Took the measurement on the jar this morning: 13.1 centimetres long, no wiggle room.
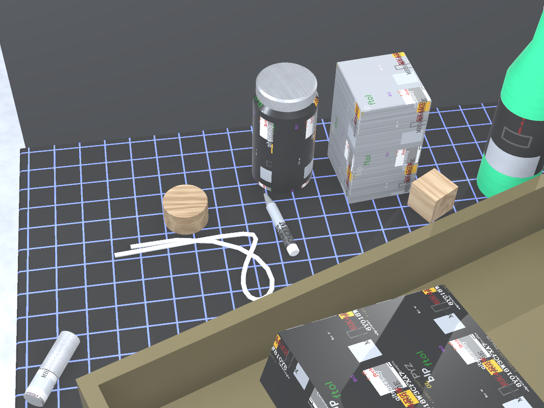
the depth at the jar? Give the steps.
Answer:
True span = 13.1 cm (as stated)
Edges: (282, 192), (287, 62)
Span in the image = sqrt((287 - 282)**2 + (192 - 62)**2) = 130 px
Focal length ~ 900 px
Depth = focal length * true span / span in the image = 900 * 13.1 / 130 = 90.7 cm
